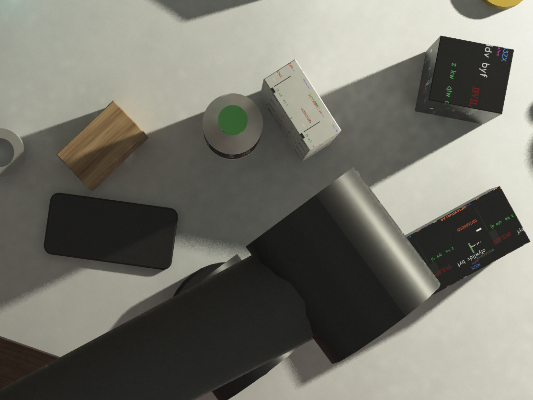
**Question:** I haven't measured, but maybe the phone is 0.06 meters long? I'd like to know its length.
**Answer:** roughly 0.14 meters

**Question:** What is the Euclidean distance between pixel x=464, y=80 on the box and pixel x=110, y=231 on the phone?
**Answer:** roughly 0.42 meters

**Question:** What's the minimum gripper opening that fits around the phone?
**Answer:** roughly 0.07 meters

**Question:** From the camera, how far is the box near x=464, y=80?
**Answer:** roughly 1.78 meters

